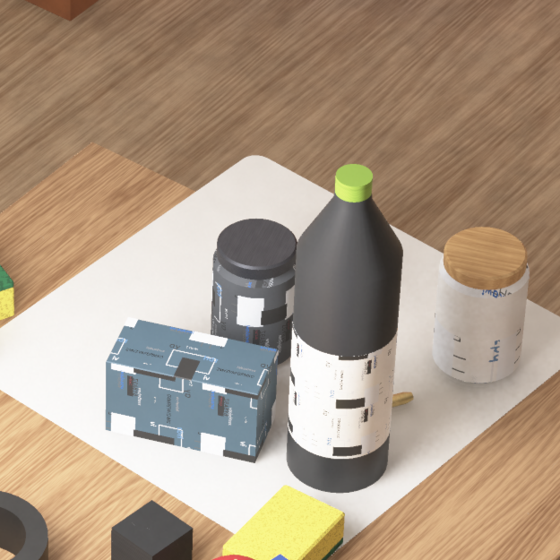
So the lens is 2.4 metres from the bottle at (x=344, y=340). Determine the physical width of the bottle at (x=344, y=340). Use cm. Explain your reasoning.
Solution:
Distance ~ 240.0 cm (from the question)
Edges: (293, 325), (397, 331)
Size in pixels = sqrt((397 - 293)**2 + (331 - 325)**2) = 104 px
Focal length ~ 3550 px
True size = distance * size in pixels / focal length = 240.0 * 104 / 3550 = 7.0 cm
